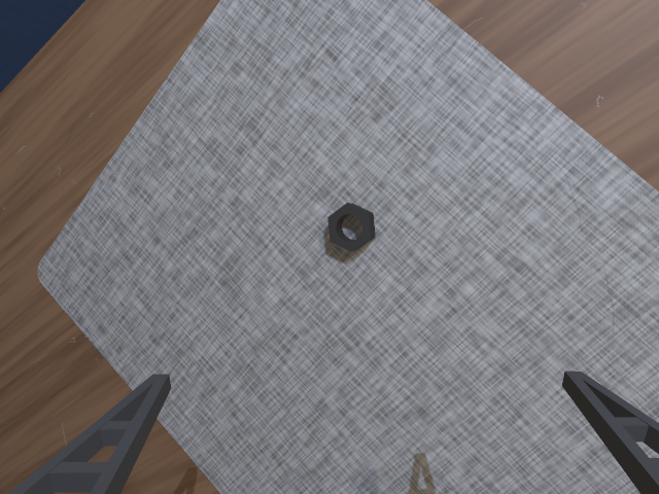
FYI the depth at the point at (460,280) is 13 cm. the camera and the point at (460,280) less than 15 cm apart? yes
